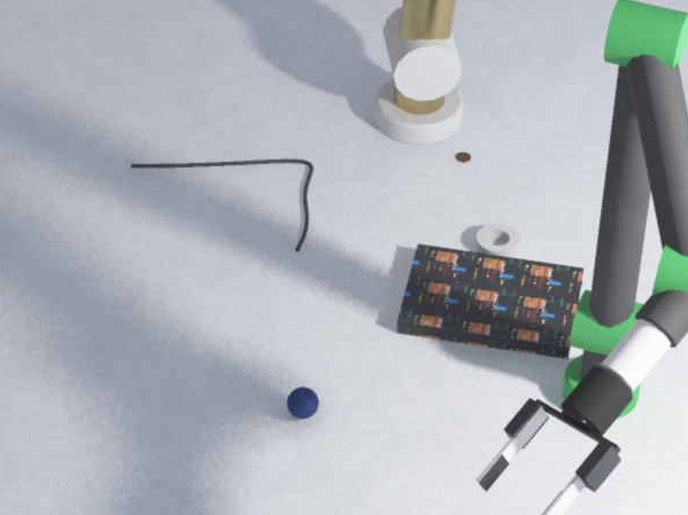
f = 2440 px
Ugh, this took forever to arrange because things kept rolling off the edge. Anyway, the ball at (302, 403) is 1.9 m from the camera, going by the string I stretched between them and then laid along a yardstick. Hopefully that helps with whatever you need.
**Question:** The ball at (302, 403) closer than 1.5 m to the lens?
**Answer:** No

